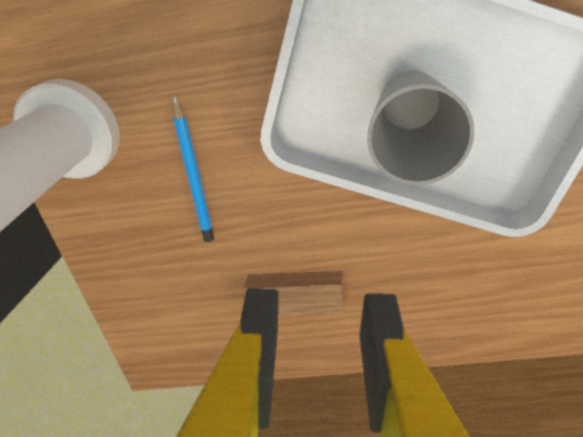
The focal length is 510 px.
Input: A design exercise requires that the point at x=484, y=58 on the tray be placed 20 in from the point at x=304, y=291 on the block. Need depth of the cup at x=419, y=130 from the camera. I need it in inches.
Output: 17.1 in
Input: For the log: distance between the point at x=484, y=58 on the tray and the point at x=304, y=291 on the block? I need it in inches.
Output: 10.8 in
